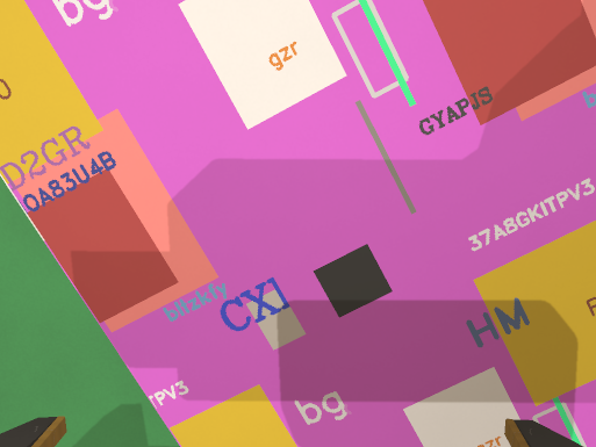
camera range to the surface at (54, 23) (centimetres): 12.6
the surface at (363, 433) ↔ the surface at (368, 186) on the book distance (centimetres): 7.1
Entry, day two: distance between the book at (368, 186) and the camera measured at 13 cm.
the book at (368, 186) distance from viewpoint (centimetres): 13
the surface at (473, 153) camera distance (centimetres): 12.6
